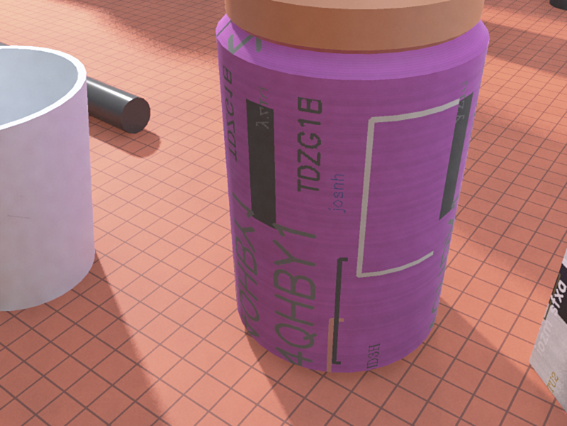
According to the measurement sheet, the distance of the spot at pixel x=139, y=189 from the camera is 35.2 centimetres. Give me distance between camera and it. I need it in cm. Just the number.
35.2
